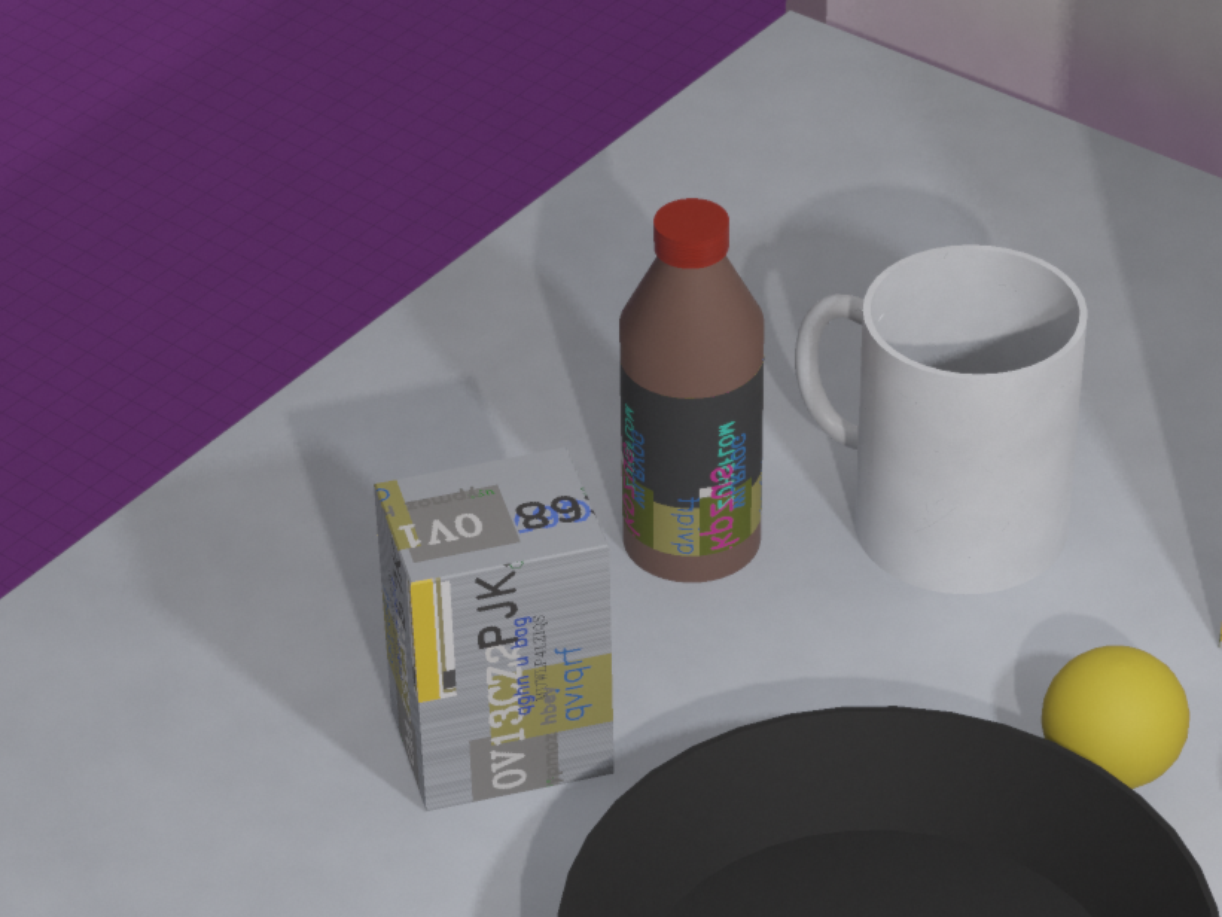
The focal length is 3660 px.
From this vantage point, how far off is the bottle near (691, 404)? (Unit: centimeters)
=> 148 centimetres
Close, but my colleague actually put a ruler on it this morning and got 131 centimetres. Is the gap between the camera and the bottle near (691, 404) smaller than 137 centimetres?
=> Yes
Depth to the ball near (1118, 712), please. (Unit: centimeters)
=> 124 centimetres
